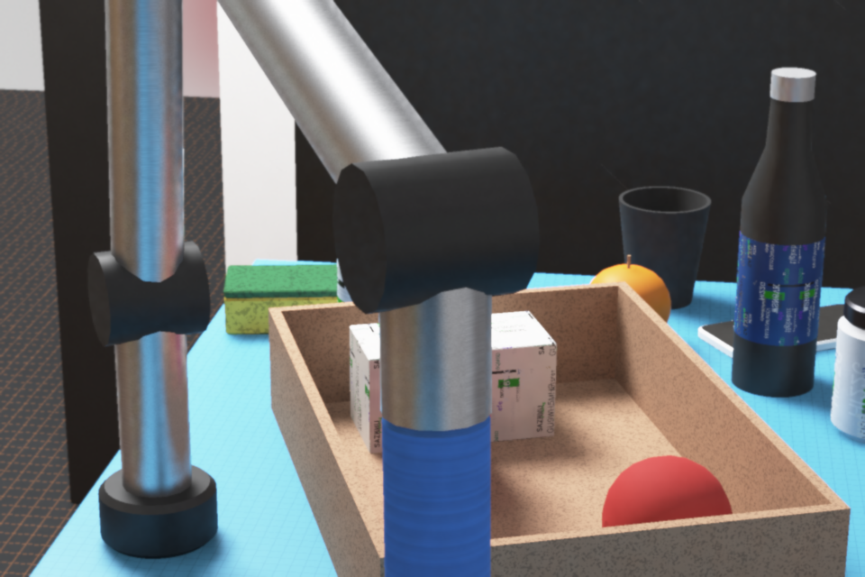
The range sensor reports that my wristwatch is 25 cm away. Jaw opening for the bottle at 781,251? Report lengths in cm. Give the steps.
Distance ≈ 134.7 cm
Opposite edges: (740, 229), (824, 235)
Size in the image = √((824 - 740)² + (235 - 229)²) = 84 px
Focal length ≈ 1910 px
Real size = distance × size in the image / focal length = 134.7 × 84 / 1910 = 5.9 cm
